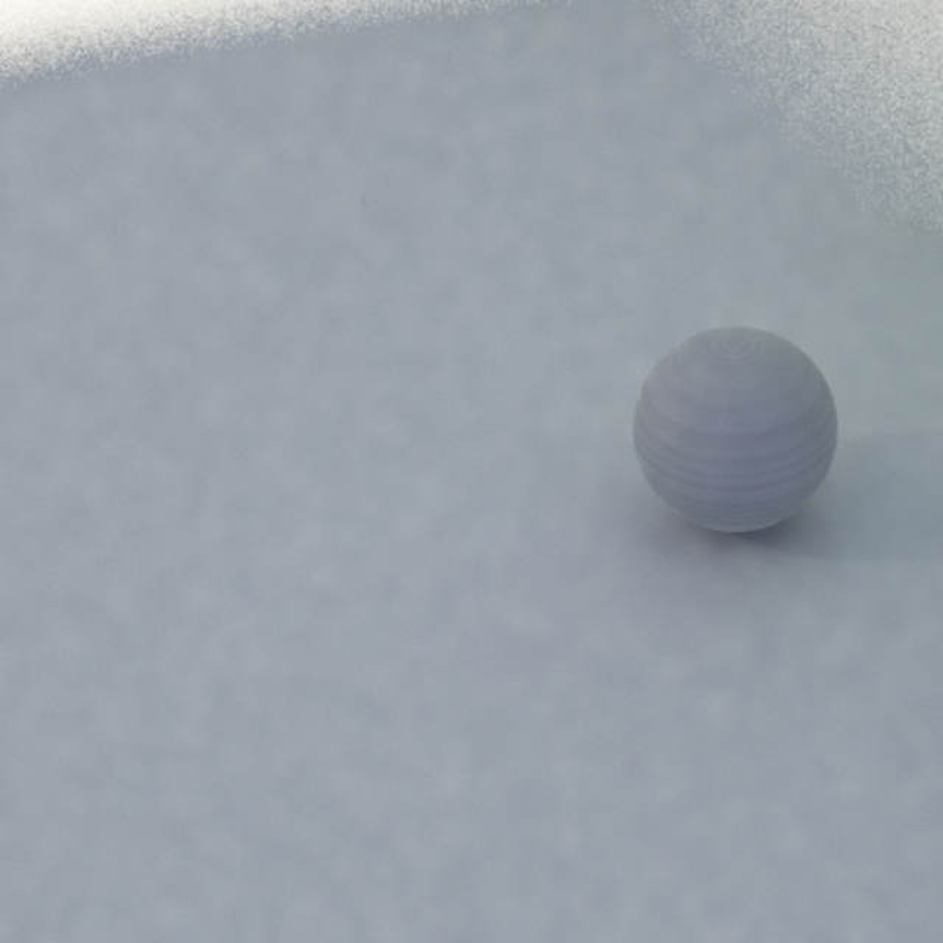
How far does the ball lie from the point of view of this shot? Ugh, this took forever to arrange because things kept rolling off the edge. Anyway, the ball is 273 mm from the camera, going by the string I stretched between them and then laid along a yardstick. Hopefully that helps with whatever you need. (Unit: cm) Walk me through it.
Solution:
Depth ≈ 27.3 cm (your figure)
There's nothing to calculate: the depth is 27.3 cm.
